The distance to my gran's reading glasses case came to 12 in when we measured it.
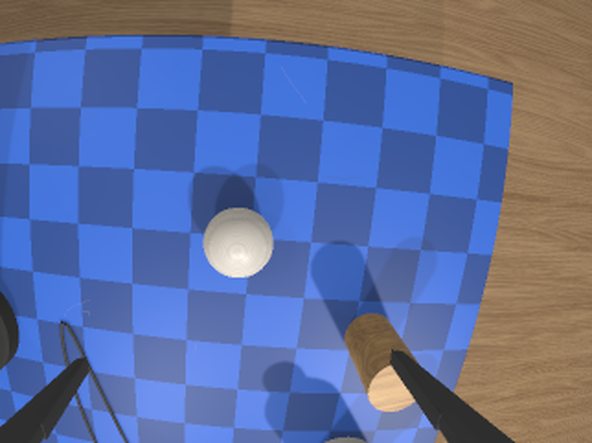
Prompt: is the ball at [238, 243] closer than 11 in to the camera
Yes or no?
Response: Yes

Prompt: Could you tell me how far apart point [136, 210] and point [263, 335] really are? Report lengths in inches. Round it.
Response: 5

